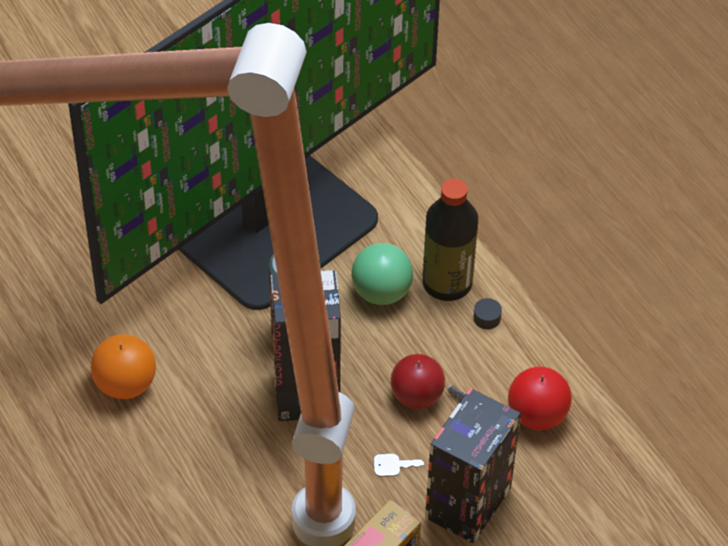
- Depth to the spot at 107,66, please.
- 6.1ft.
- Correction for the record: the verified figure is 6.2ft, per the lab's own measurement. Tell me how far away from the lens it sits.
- 6.2ft.
